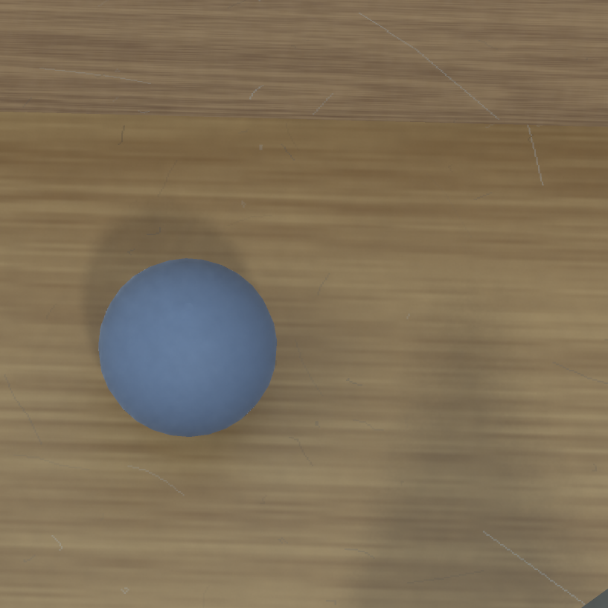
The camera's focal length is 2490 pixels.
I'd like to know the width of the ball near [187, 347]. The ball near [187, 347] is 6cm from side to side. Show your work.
Real span ≈ 6.0 cm (given)
No estimate is needed, so the answer is 6.0 cm.
